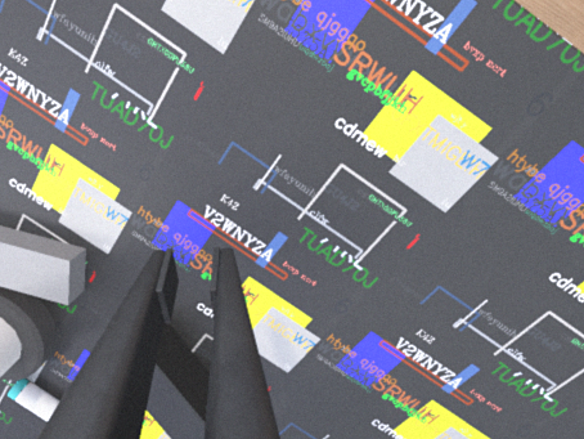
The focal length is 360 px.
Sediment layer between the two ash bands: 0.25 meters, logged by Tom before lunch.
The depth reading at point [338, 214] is 0.24 meters.
